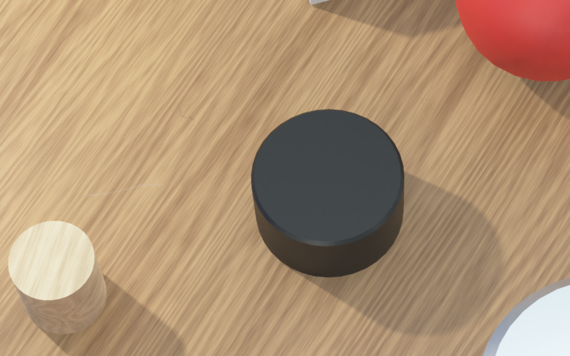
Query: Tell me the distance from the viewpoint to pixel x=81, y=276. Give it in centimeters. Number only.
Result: 59.5
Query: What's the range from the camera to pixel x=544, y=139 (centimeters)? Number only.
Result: 64.3
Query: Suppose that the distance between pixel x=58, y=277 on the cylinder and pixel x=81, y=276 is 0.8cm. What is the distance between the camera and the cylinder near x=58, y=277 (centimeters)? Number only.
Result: 62.5
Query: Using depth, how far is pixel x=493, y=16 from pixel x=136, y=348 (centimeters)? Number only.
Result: 17.3
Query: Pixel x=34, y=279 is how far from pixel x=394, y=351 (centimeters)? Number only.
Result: 12.8
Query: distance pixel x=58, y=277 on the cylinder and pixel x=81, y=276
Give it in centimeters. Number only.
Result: 0.8
